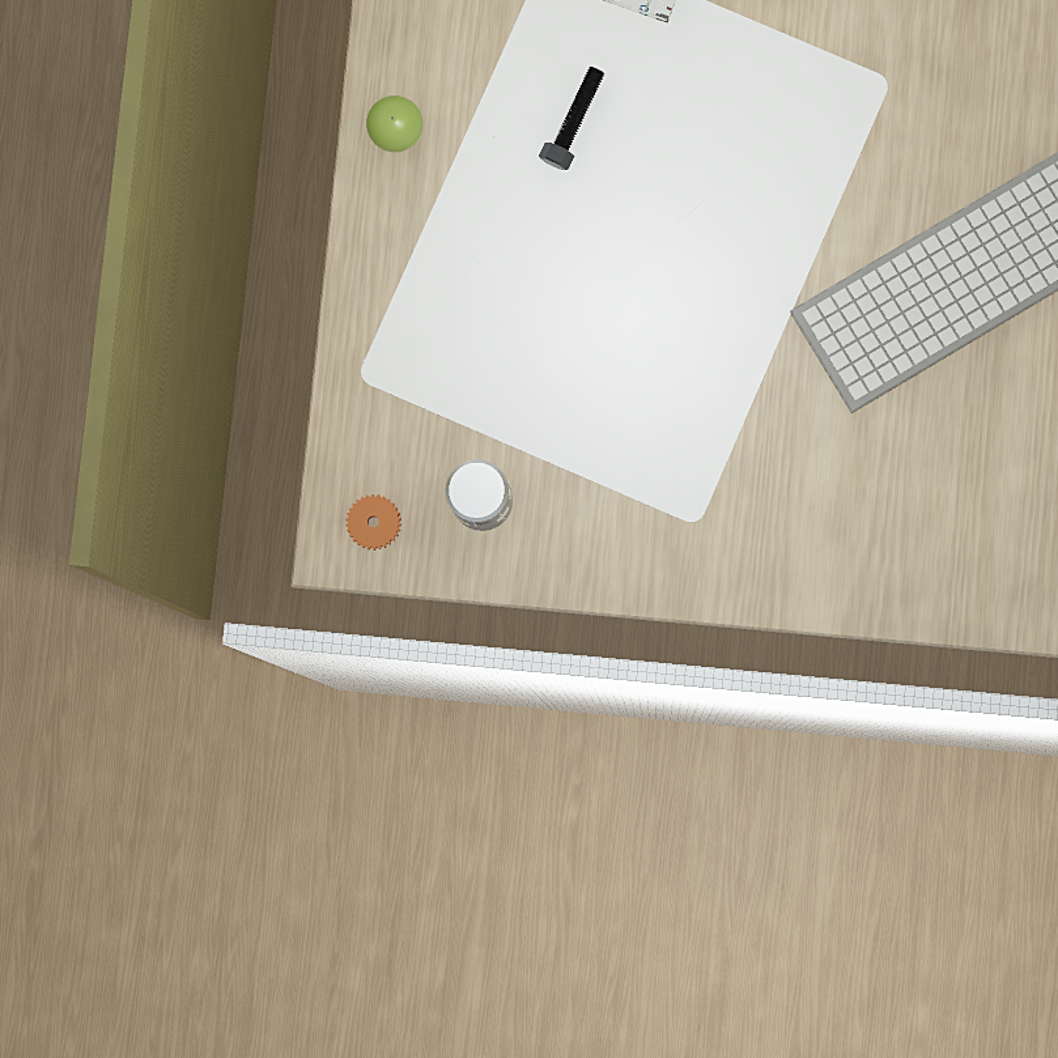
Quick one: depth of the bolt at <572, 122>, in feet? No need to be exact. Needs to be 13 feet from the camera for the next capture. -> 12 feet.
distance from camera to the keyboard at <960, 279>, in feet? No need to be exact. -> 12 feet.
